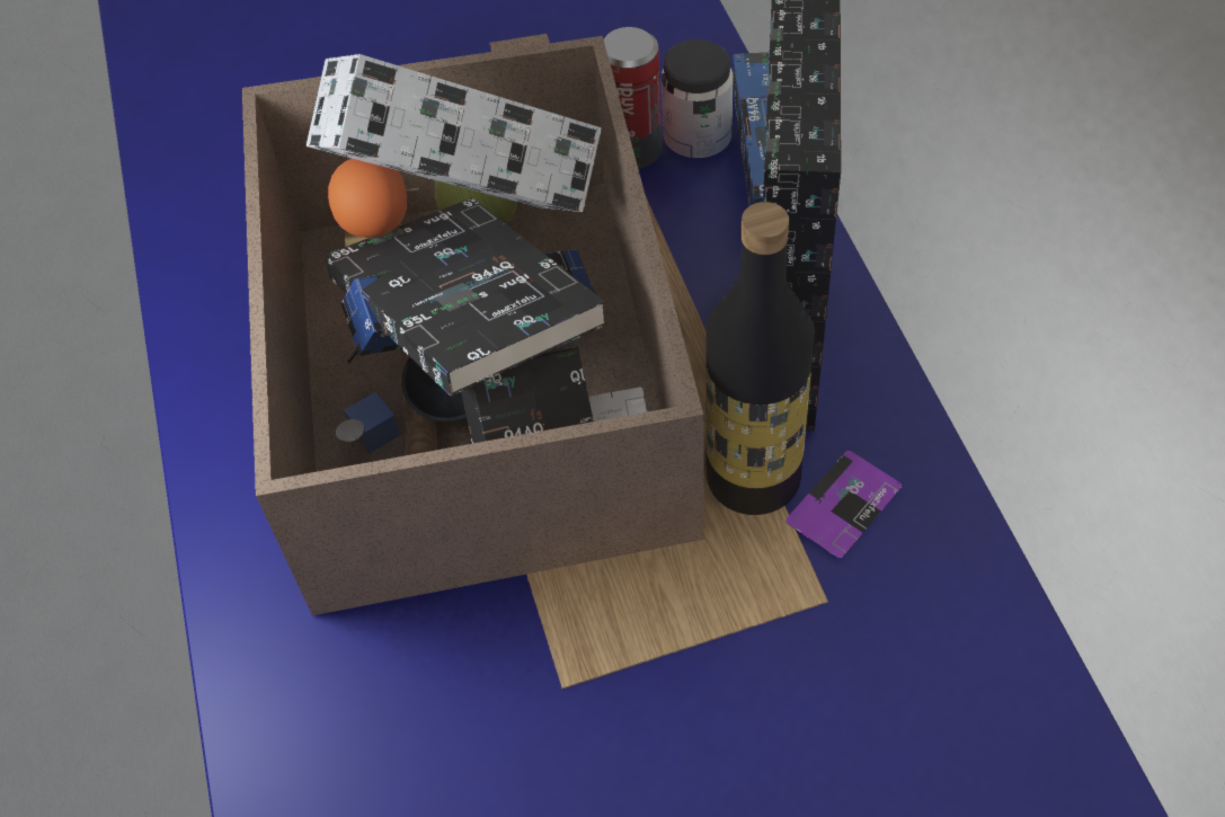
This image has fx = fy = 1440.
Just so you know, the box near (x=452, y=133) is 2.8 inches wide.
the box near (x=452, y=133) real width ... 2.8 inches
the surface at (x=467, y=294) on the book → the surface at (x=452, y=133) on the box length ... 4.7 inches
